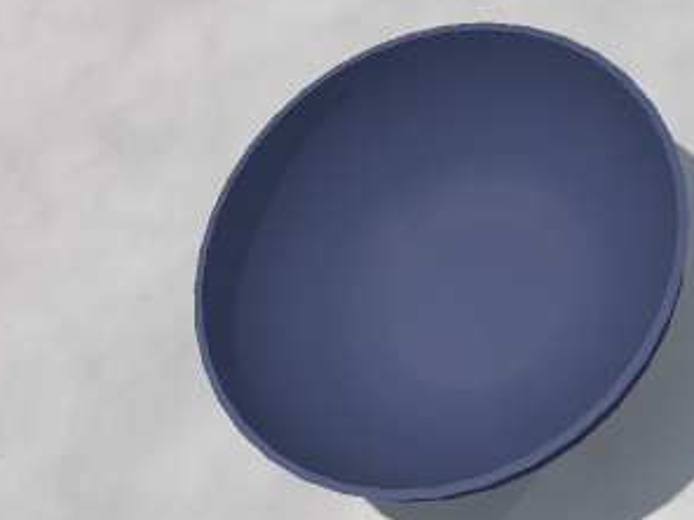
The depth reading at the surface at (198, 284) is 33.2 centimeters.
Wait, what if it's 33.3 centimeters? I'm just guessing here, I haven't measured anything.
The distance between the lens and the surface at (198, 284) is 33.2 centimeters.
